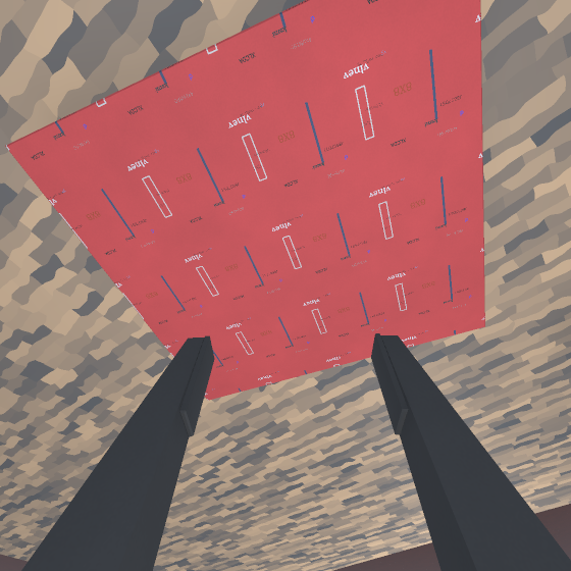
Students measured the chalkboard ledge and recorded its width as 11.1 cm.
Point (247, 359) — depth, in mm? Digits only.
248
